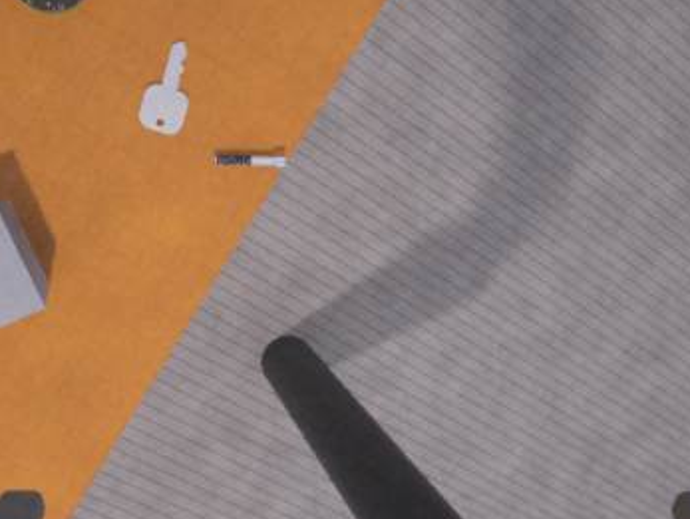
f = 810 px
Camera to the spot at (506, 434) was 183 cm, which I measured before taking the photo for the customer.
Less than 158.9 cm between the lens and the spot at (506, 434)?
No.

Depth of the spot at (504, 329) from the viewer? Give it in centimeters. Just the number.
177.3

